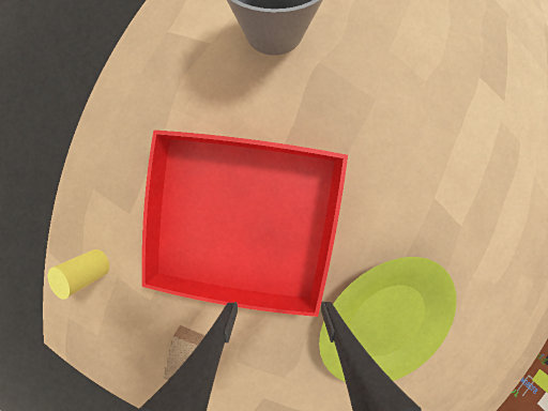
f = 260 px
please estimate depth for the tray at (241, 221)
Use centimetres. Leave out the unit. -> 24.5
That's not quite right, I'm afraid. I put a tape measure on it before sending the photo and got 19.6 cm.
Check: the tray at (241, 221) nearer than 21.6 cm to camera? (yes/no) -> Yes.
